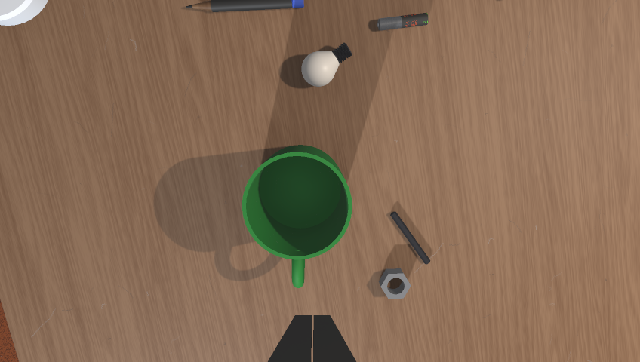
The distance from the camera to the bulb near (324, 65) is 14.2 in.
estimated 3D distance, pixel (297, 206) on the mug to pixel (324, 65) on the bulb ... 5.3 in.
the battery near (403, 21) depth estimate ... 14.8 in.
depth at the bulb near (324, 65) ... 14.2 in.
